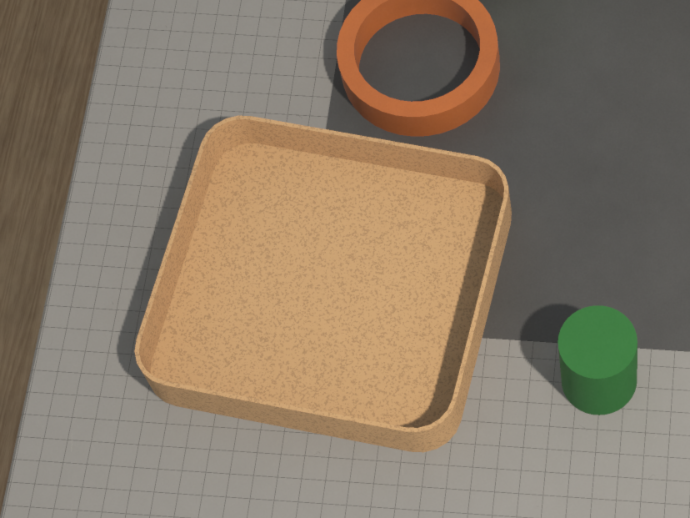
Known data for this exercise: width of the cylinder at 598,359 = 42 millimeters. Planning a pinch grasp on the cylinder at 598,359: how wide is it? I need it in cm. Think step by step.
Physical size ≈ 4.2 cm, as given
Answer: 4.2 cm
